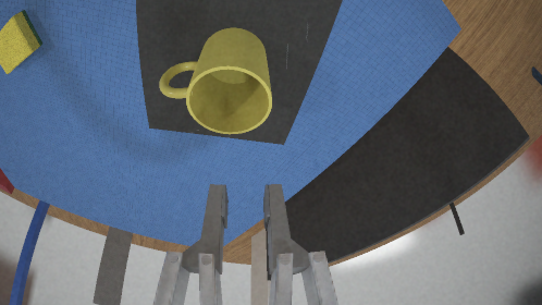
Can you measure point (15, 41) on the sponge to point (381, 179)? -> around 32.1 inches
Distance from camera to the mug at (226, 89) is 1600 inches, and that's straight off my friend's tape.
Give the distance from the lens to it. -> It looks closer to 10.4 inches, so I'd double-check that 1600 inches.
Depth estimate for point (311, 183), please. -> around 34.3 inches
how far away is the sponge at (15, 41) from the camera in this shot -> around 5.4 inches
